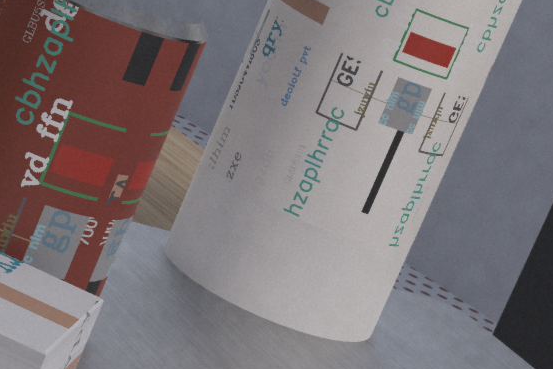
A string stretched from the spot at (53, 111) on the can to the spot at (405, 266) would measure 452.6 cm.
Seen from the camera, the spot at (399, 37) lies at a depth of 88 cm.
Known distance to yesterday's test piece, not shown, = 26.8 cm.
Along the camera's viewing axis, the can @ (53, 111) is 74.4 cm out.
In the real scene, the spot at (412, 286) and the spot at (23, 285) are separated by 439.6 cm, point to point.
